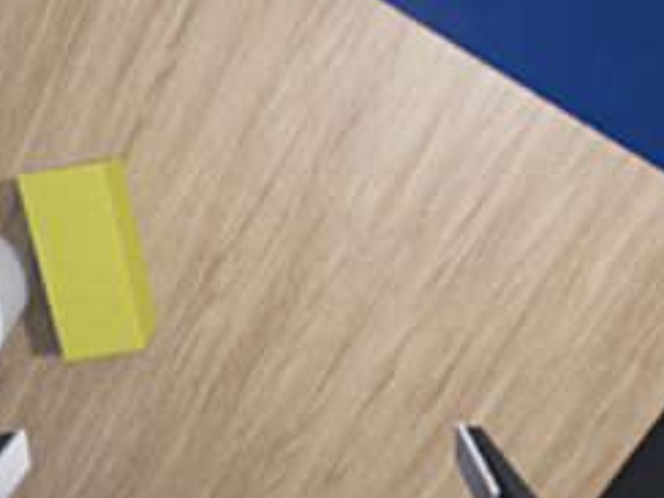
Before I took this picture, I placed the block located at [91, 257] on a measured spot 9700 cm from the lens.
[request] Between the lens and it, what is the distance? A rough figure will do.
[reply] I think there's been a mix-up: it looks like 33 cm, not 9700 cm.
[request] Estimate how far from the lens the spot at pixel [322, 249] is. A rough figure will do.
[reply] approx. 39 cm
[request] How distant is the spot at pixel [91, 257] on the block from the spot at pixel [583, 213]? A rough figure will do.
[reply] approx. 31 cm
